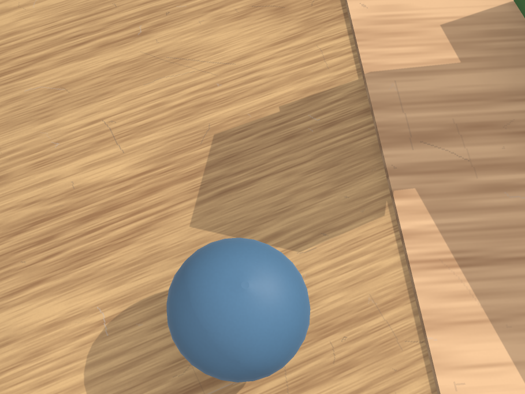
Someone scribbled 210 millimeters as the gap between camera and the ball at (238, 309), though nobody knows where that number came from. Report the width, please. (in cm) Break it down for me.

Depth ≈ 18.7 cm
Edge pixels: (167, 315), (309, 304)
Size in the image = √((309 − 167)² + (315 − 304)²) = 142 px
Focal length ≈ 660 px
Actual size = depth × size in the image / focal length = 18.7 × 142 / 660 = 4.0 cm
